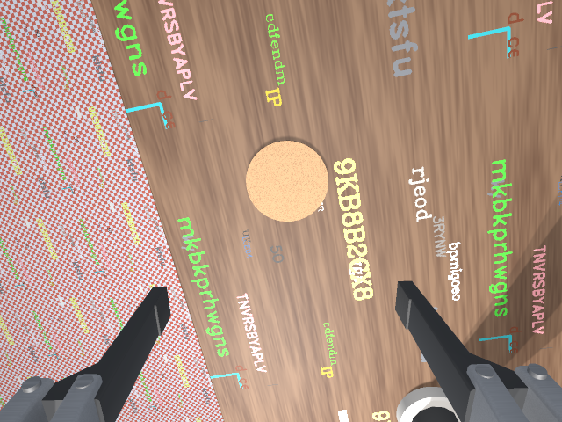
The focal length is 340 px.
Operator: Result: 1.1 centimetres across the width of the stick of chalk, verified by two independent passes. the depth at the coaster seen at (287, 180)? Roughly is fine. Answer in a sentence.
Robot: The camera sees the coaster seen at (287, 180) at a depth of 39 centimetres.
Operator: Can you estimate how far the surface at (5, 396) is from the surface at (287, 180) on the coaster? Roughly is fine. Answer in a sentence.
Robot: A straight line from the surface at (287, 180) on the coaster to the surface at (5, 396) would be 170 centimetres long.
